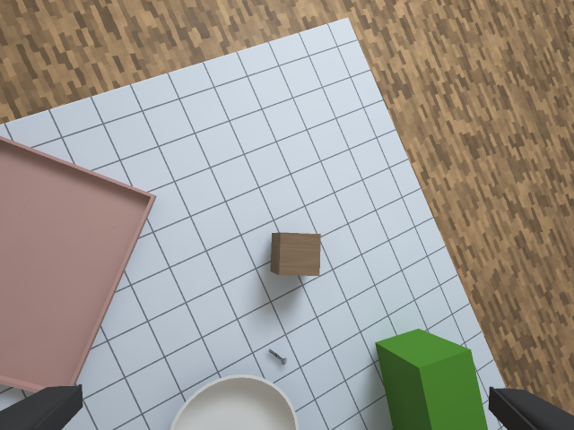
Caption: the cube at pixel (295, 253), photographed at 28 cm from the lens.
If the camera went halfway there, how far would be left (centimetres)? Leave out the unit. 14
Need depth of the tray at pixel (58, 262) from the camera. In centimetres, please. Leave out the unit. 26.6
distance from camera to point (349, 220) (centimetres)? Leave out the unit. 33
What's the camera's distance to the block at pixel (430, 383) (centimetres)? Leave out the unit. 26.4
